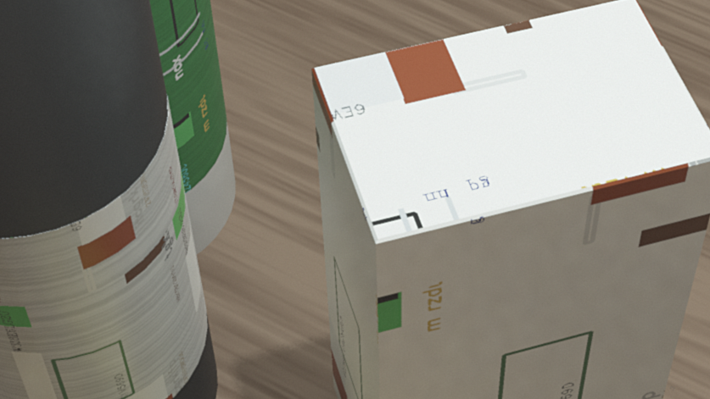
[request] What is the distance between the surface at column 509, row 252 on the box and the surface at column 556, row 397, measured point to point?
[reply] 4 inches
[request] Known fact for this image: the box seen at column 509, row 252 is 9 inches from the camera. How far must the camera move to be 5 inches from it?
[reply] 4 inches
